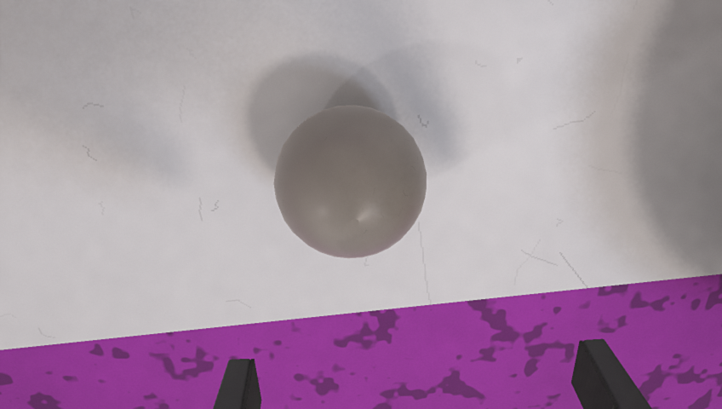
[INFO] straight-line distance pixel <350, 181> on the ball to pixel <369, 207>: 0.7 centimetres
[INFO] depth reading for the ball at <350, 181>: 13 centimetres
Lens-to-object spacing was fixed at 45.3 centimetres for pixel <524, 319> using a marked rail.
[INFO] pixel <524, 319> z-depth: 45.3 centimetres
